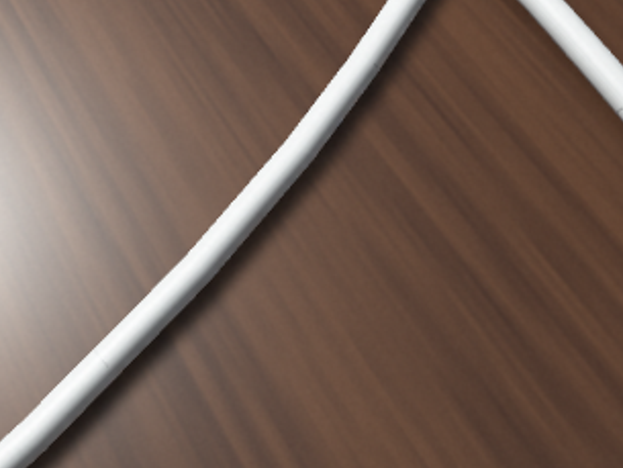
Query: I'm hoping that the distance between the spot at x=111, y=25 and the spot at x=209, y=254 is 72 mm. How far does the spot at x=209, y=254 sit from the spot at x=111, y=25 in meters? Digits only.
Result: 0.065
